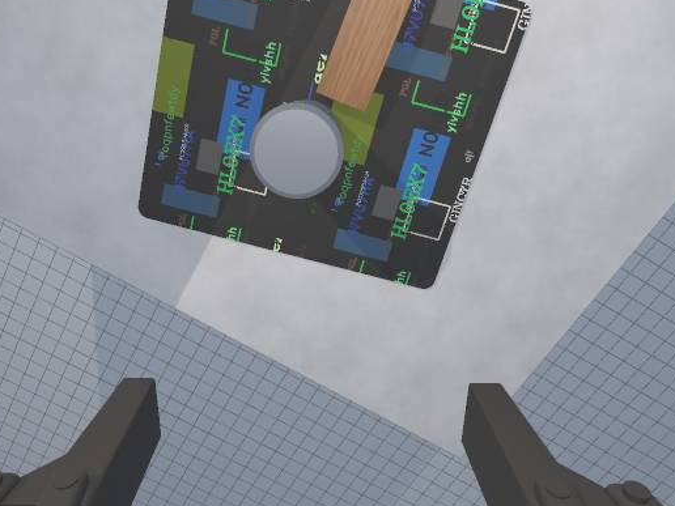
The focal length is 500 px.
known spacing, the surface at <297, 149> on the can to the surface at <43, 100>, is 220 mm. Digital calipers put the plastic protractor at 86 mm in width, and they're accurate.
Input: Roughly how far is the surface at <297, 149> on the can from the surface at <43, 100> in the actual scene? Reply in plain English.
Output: As the crow flies, the surface at <297, 149> on the can to the surface at <43, 100> is 220 mm.
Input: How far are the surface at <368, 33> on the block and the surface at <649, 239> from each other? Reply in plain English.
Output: A straight line from the surface at <368, 33> on the block to the surface at <649, 239> would be 1076 mm long.
